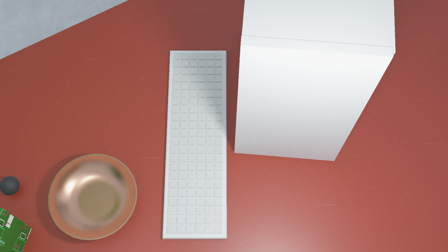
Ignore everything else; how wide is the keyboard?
5.1 inches.
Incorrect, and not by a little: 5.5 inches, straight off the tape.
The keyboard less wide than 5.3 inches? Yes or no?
No.
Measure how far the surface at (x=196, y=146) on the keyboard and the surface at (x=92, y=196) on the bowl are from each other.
10.3 inches.
